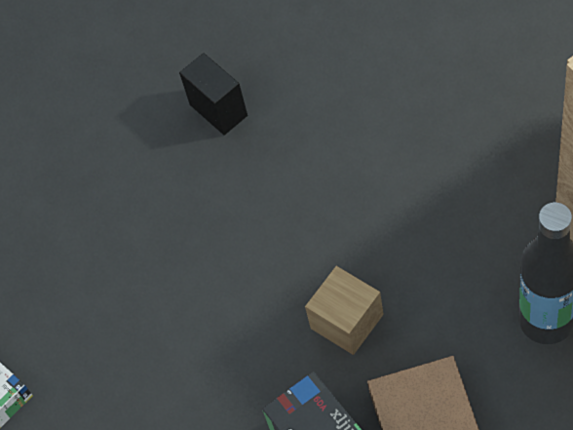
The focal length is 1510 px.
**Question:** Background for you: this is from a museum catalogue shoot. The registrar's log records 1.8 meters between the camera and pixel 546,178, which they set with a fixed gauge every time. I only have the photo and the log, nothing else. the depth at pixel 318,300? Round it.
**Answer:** Roughly 1.7 meters.

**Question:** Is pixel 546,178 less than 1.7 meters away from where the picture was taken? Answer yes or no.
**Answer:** No.

